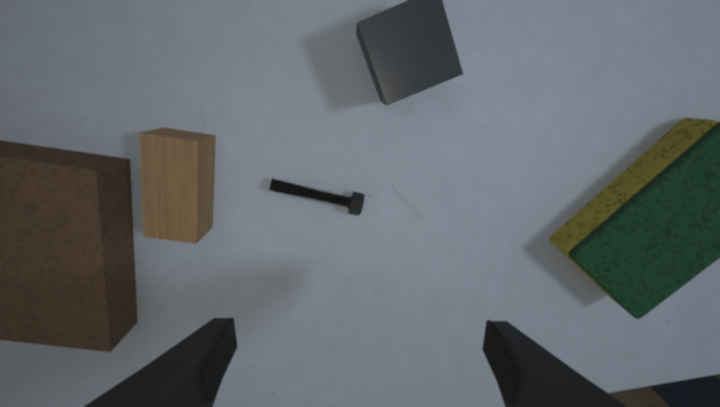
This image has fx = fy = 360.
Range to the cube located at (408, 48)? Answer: 6.1 inches.
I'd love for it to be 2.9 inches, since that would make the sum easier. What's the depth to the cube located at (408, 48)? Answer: 6.1 inches.
